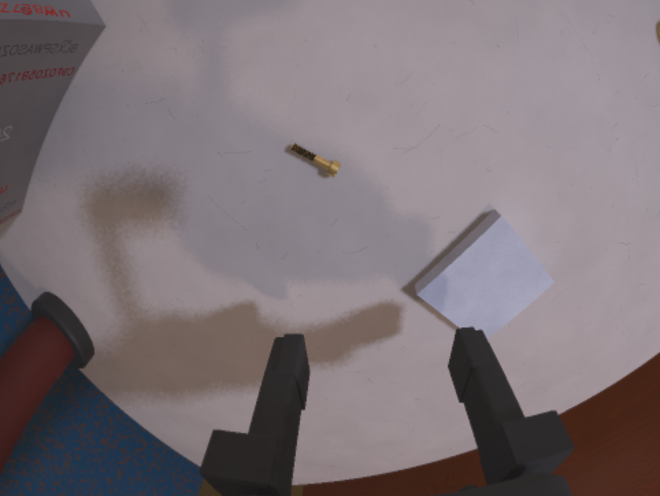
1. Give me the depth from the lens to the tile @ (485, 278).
Approx. 14.6 centimeters
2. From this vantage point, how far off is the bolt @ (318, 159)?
Approx. 13.3 centimeters
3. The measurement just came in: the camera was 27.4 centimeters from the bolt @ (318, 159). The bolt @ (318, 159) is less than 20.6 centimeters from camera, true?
No
